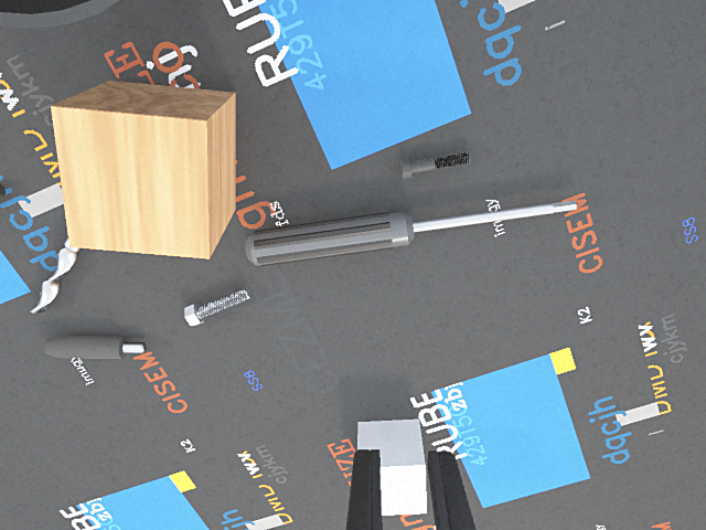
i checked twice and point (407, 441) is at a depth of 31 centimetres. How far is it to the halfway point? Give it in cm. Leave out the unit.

15.5

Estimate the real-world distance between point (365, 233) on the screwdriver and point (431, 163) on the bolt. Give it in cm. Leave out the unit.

4.1

